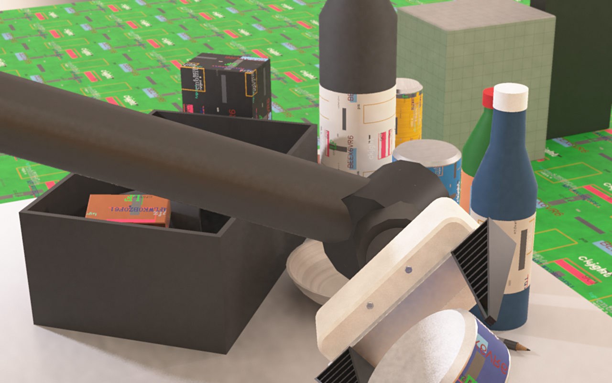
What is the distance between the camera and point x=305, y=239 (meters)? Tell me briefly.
Point x=305, y=239 has a depth from the camera of 1.189 m.
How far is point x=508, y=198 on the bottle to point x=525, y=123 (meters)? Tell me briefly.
The 3D distance between point x=508, y=198 on the bottle and point x=525, y=123 comes to 0.069 m.
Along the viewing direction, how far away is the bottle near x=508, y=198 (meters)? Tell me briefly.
In camera coordinates, the bottle near x=508, y=198 has a depth of 0.947 m.
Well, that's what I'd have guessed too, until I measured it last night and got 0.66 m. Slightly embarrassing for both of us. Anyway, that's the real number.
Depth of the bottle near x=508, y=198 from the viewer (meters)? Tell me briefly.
Along the camera's viewing axis, the bottle near x=508, y=198 is 0.66 m out.
